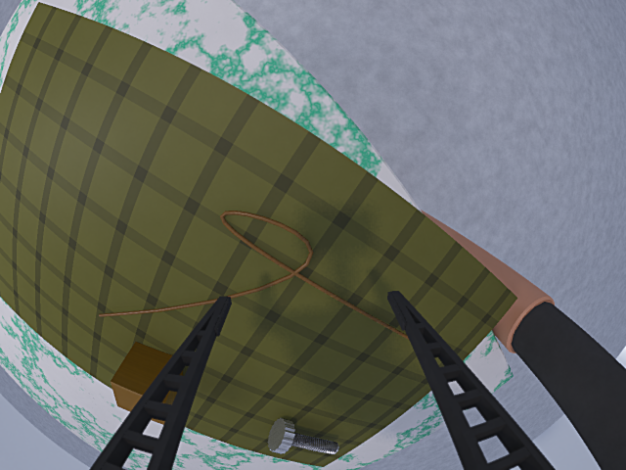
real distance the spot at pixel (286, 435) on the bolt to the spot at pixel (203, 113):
34.2 cm.
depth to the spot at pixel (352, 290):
23.9 cm.
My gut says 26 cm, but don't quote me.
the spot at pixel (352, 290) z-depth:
23.9 cm.
